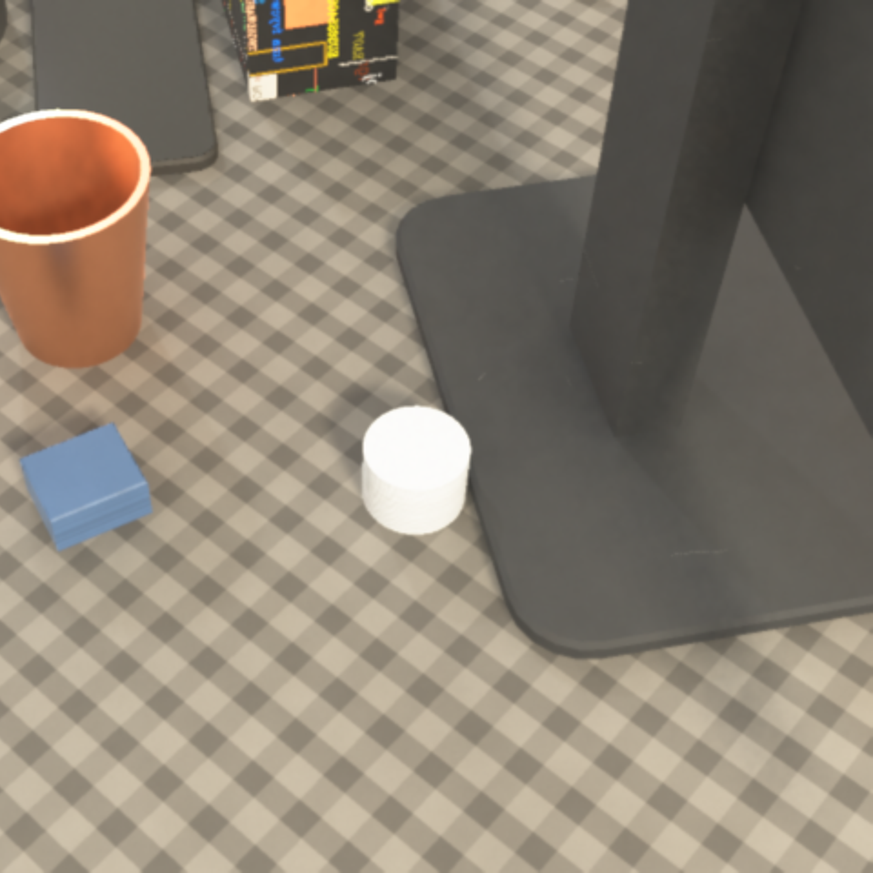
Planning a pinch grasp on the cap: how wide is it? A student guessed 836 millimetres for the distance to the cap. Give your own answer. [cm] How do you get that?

Depth: about 51.3 cm
Opposite edges: (365, 468), (467, 473)
Size in the image = sqrt((467 - 365)^2 + (473 - 468)^2) = 102 px
Focal length: about 1500 px
Physical size = depth * size in the image / focal length = 51.3 * 102 / 1500 = 3.5 cm
